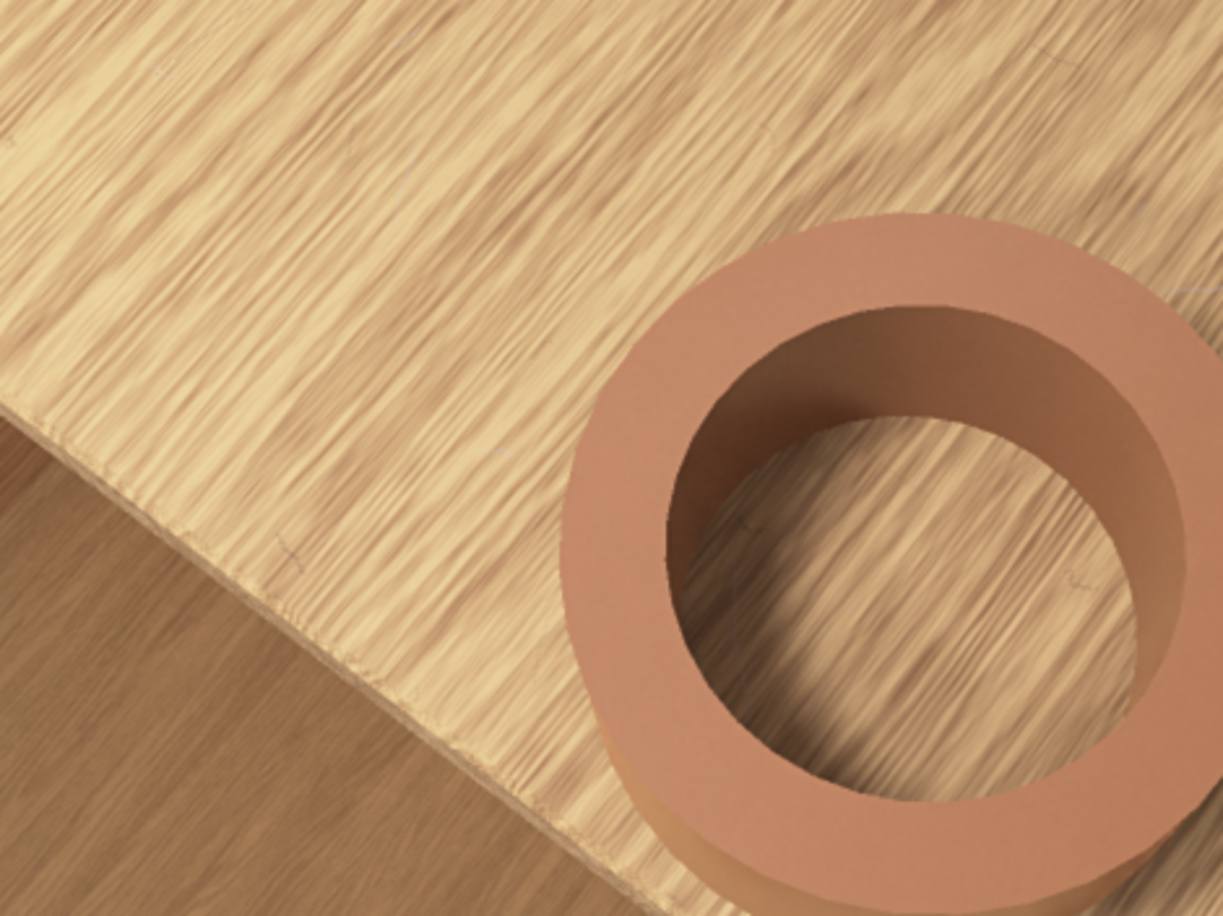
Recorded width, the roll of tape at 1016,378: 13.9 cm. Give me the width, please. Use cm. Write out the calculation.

Real span ≈ 13.9 cm (given)
There's nothing to calculate: the width is 13.9 cm.
